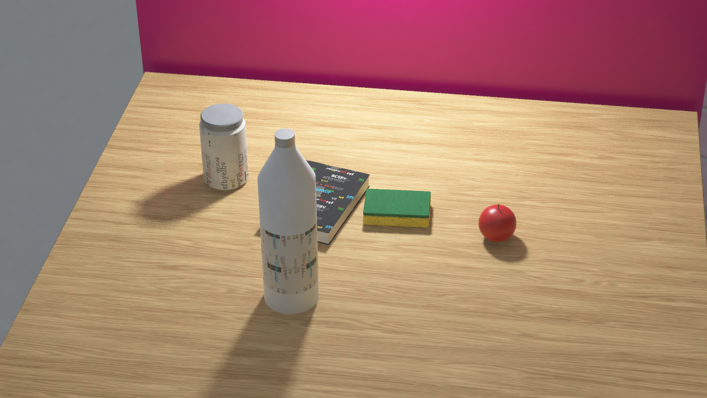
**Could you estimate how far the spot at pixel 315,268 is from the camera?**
2.27 meters

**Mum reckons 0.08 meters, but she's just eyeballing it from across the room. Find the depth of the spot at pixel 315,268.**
2.27 meters

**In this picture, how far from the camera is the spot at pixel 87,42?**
4.6 meters

